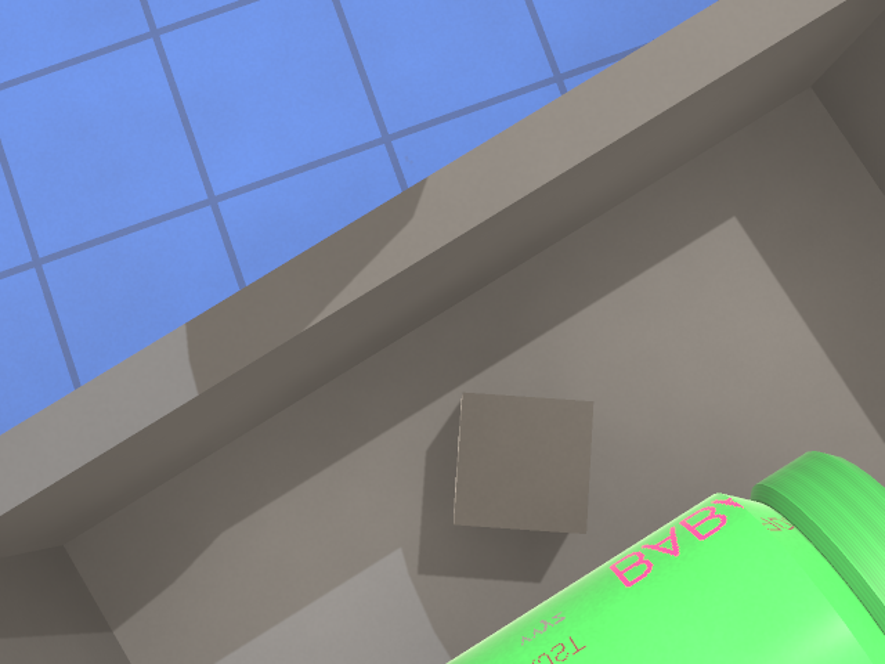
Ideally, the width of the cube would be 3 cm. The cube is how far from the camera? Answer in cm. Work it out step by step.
Real span ≈ 2.4 cm
Edges: (458, 458), (589, 467)
Span in the image = √((589 − 458)² + (467 − 458)²) = 131 px
Focal length ≈ 1170 px
Distance from the camera = focal length × real span ÷ span in the image = 1170 × 2.4 ÷ 131 = 21.4 cm
